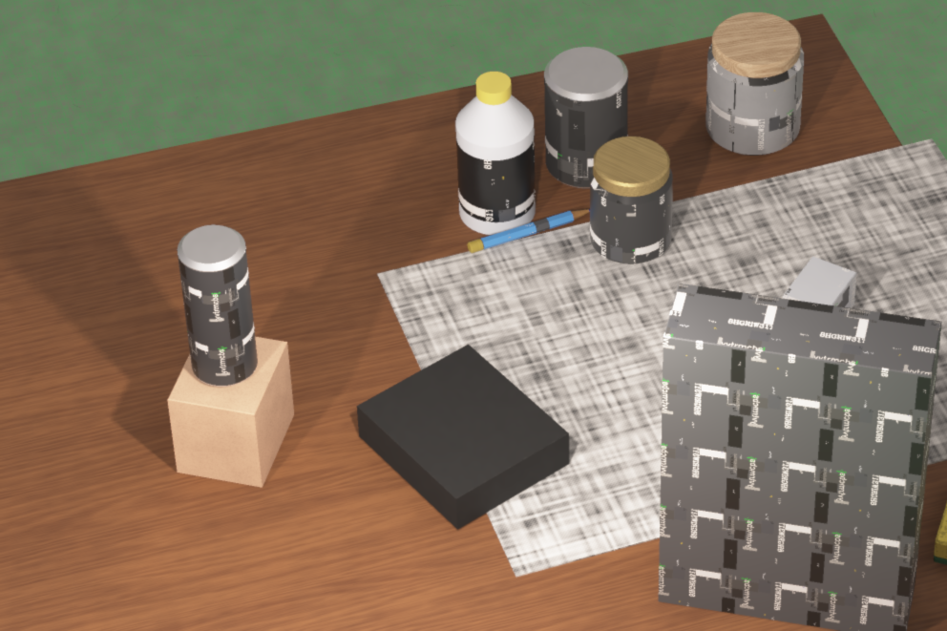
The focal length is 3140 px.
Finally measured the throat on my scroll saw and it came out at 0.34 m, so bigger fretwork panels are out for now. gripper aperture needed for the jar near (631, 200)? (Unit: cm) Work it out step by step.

Distance: about 270.9 cm
Edges: (590, 200), (671, 200)
Size in the image = 671 - 590 = 81 px
Physical size = distance * size in the image / focal length = 270.9 * 81 / 3140 = 7.0 cm
